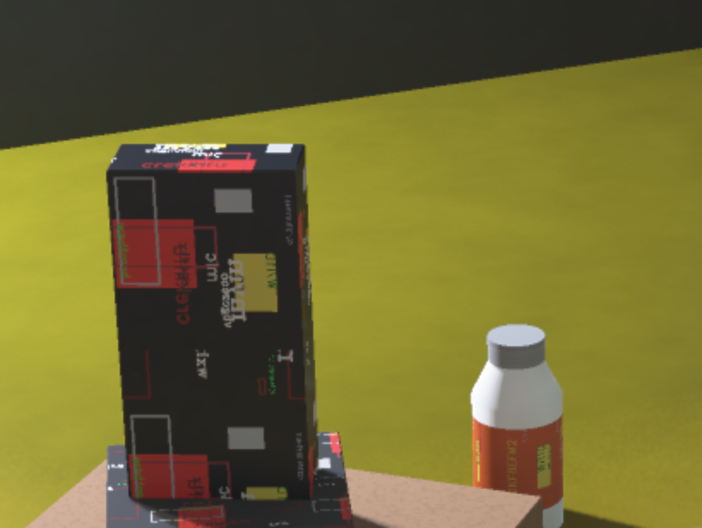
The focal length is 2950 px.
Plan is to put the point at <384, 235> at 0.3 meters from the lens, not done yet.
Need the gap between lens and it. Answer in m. Around 2 meters.
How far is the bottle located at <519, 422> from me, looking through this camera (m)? Around 1.5 meters.
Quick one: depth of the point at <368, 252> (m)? Around 2 meters.
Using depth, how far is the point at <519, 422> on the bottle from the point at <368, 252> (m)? Around 0.4 meters.
